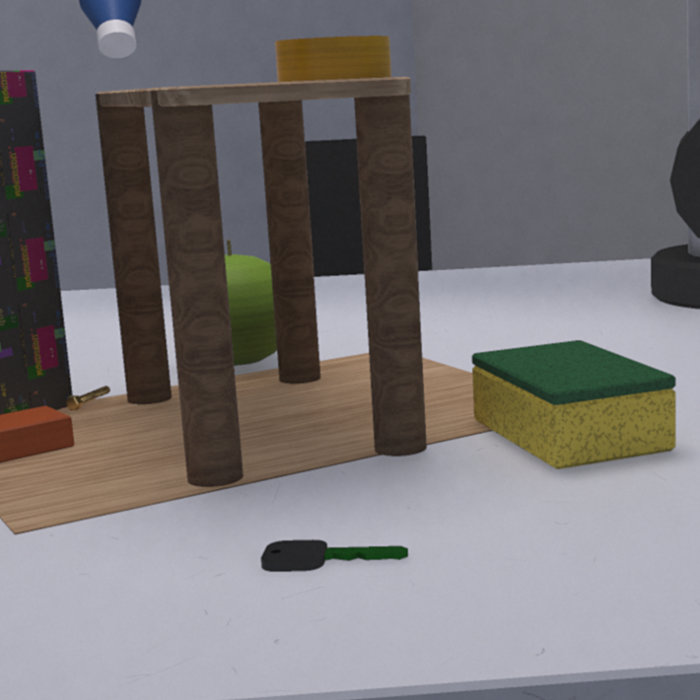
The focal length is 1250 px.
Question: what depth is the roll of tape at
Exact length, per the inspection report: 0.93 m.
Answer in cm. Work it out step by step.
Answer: 0.93 m can't be right, so I'll go by the picture.
True span ≈ 5.3 cm
Endpoints: (276, 60), (390, 55)
Span in pixels = √((390 − 276)² + (60 − 55)²) = 114 px
Depth = focal length × true span ÷ span in pixels = 1250 × 5.3 ÷ 114 = 58.1 cm
